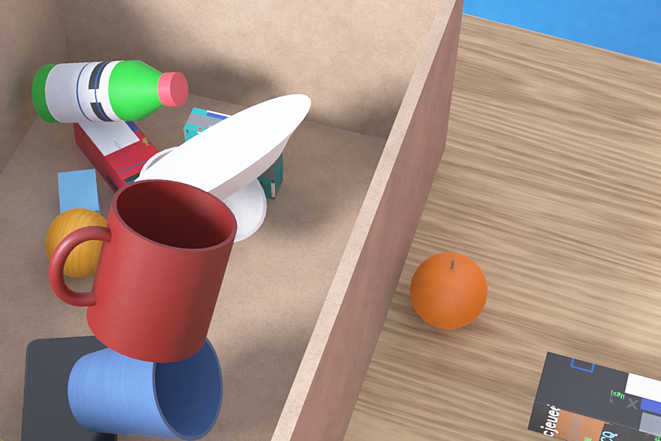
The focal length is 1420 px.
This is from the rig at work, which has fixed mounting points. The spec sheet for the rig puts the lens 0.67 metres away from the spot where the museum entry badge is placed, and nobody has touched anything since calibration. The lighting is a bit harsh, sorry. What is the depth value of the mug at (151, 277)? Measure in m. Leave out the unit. 0.952
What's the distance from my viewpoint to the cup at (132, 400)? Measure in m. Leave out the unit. 1.014
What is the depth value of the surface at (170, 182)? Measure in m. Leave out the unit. 1.01
